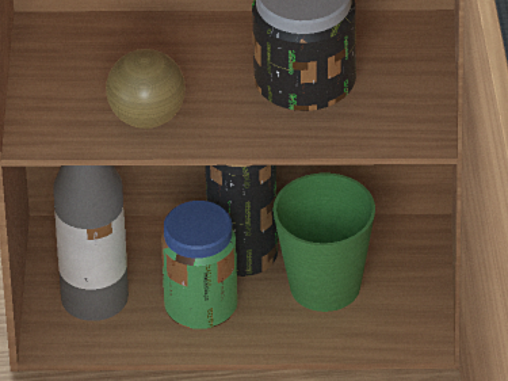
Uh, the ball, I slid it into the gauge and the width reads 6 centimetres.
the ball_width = 6 centimetres.
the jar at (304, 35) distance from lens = 345 centimetres.
